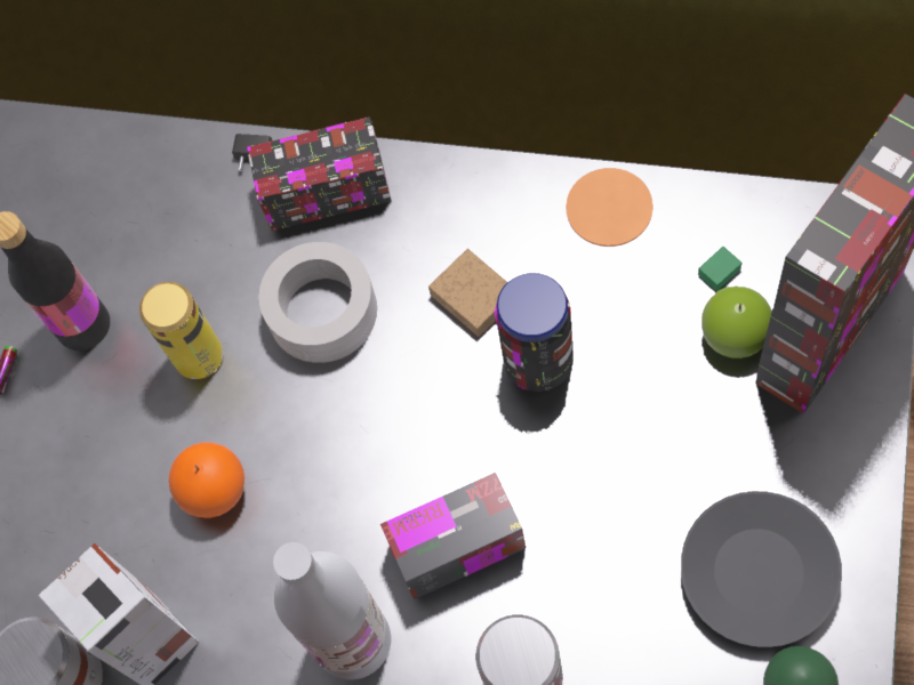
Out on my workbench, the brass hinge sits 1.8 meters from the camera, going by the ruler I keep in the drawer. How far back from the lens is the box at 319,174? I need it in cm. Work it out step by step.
True size ~ 13.2 cm
Edges: (256, 189), (380, 159)
Apparent size = sqrt((380 - 256)**2 + (189 - 159)**2) = 128 px
Focal length ~ 1540 px
Distance = focal length * true size / apparent size = 1540 * 13.2 / 128 = 158.8 cm
